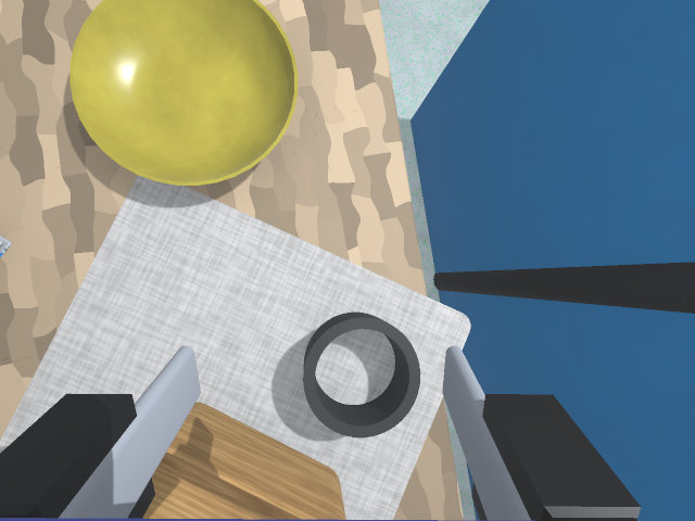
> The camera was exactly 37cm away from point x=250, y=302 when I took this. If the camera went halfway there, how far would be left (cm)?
18.5 centimetres
